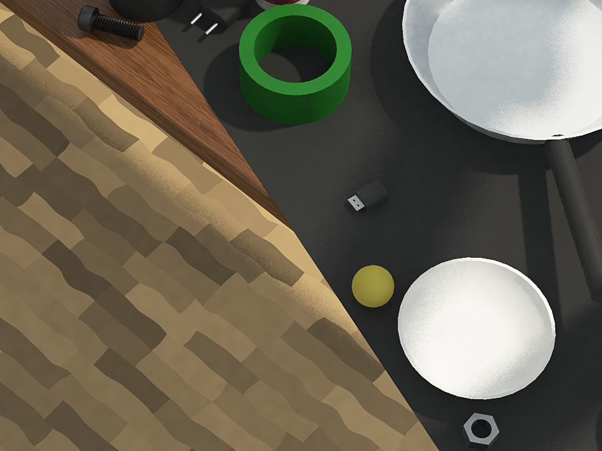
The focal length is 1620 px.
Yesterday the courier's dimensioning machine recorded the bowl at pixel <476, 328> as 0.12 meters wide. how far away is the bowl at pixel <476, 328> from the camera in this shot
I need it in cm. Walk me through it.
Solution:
Actual span = 12.0 cm (given)
Endpoints: (398, 328), (554, 328)
Span in pixels = 554 − 398 = 156 px
Distance = focal length × actual span / span in pixels = 1620 × 12.0 / 156 = 124.6 cm
